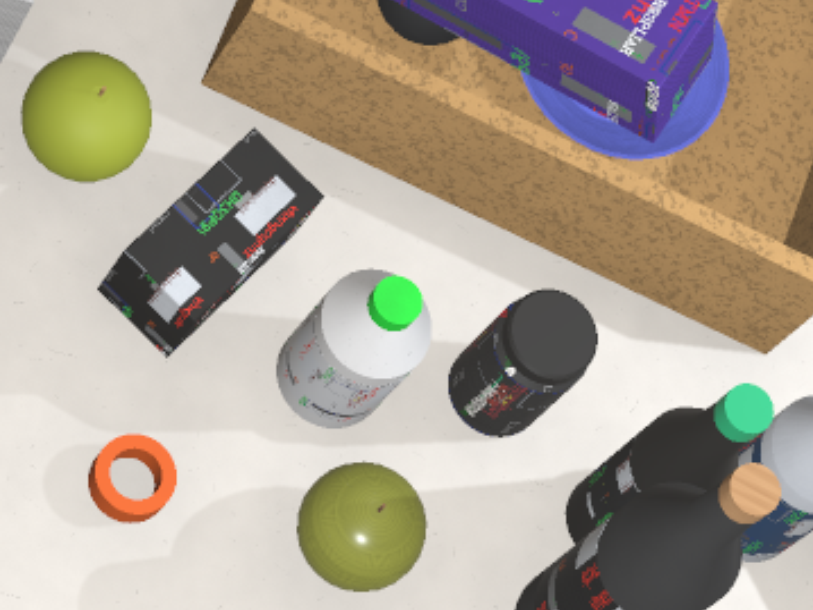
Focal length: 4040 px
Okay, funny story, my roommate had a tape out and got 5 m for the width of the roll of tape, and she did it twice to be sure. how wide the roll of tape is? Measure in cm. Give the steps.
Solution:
5 m can't be right, so I'll go by the picture.
Distance ≈ 240.5 cm
Endpoints: (101, 509), (163, 447)
Apparent size = √((163 - 101)² + (509 - 447)²) = 88 px
Real size = distance × apparent size / focal length = 240.5 × 88 / 4040 = 5.2 cm
